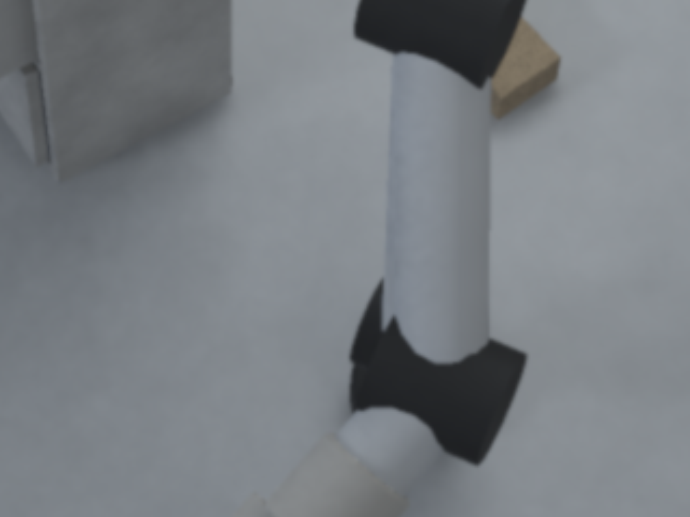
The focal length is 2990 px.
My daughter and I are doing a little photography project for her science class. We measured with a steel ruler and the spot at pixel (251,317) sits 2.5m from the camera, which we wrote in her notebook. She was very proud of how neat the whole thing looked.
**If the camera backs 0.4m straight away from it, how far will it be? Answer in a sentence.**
Going by the figure you gave, it's 2.9m.

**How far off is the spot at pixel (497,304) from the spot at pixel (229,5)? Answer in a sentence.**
I get 0.34m.

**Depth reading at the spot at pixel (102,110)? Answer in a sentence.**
The camera is 2.49m from the spot at pixel (102,110).

